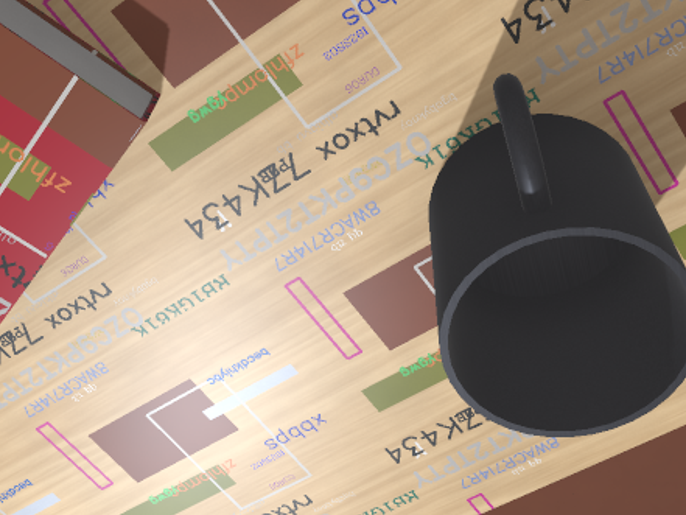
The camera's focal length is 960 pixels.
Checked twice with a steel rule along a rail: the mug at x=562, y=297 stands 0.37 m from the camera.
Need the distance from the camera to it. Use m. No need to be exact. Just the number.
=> 0.37
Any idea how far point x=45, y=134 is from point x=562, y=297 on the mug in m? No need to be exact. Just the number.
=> 0.2
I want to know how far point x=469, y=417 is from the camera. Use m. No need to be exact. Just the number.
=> 0.41
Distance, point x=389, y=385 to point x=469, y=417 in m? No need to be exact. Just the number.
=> 0.04
